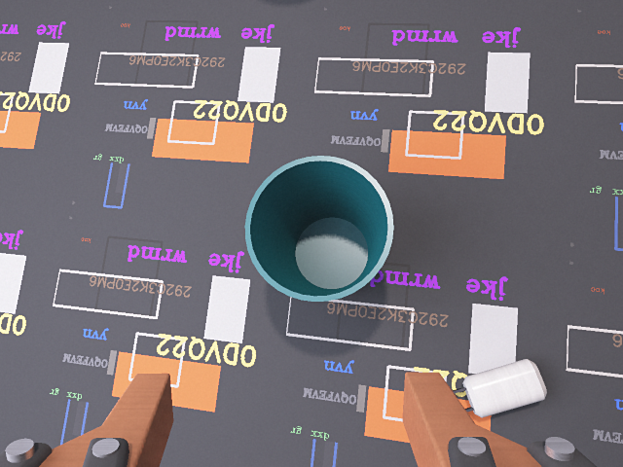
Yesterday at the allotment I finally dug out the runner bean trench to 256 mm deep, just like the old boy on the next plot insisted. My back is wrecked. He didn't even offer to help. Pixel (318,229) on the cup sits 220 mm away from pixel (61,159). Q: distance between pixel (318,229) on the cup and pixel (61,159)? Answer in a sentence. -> I'll go with the given 220 mm.
